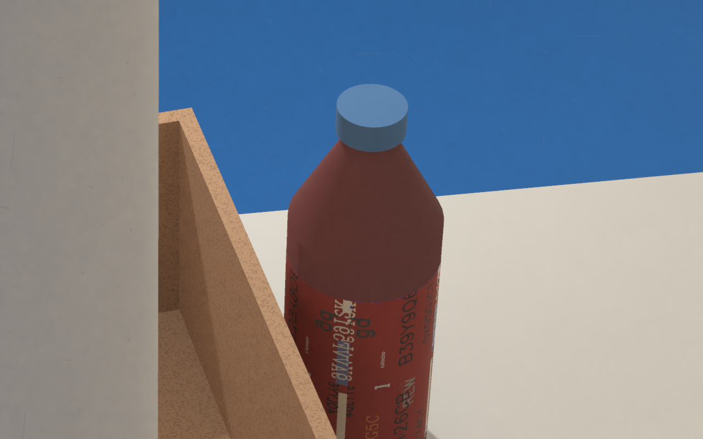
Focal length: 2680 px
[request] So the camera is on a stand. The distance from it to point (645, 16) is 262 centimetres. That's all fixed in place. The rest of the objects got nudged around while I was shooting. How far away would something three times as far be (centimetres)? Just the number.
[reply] 786
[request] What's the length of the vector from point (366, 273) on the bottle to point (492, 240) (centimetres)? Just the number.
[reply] 24
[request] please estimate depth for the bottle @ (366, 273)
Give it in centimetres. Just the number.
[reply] 113
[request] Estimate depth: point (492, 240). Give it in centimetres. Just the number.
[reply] 136
